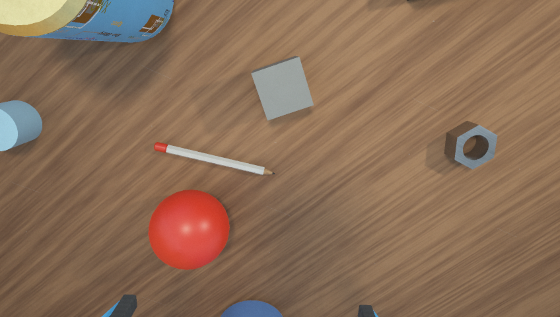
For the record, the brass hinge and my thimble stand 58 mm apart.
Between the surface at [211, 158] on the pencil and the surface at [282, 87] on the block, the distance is 86 mm.
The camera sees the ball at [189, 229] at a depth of 235 mm.
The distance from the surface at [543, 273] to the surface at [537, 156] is 125 mm.
